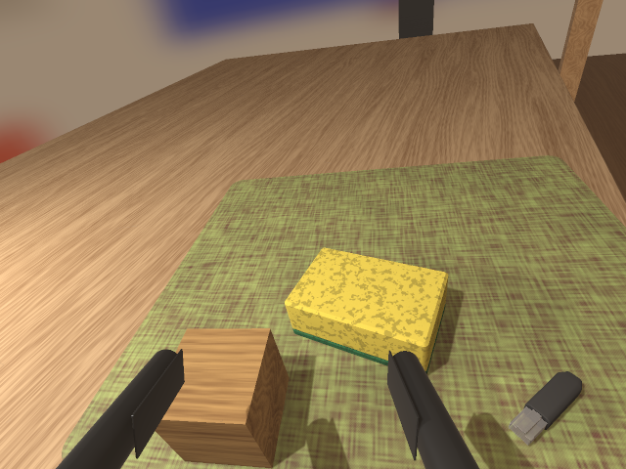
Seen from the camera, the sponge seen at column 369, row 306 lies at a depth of 24 cm.
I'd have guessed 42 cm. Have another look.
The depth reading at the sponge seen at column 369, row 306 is 24 cm.
